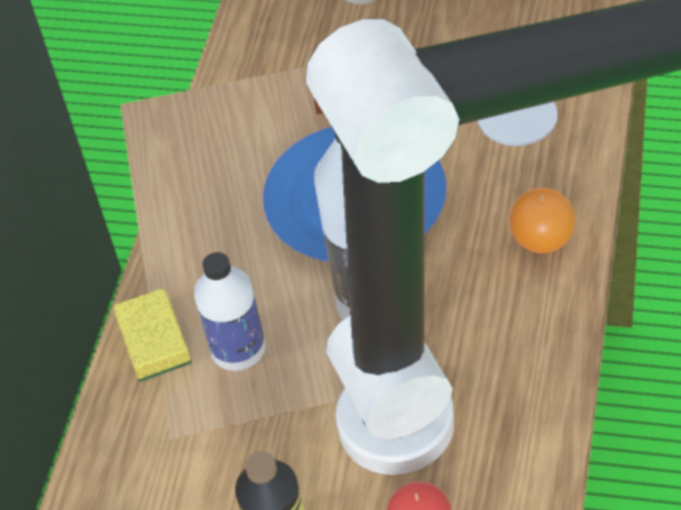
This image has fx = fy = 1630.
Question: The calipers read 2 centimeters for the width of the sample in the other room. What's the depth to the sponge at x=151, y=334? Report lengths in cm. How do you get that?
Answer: Real size ≈ 6.2 cm
Opposite edges: (125, 344), (177, 325)
Apparent size = √((177 - 125)² + (344 - 325)²) = 55 px
Depth = focal length · real size / apparent size = 1630 · 6.2 / 55 = 183.7 cm
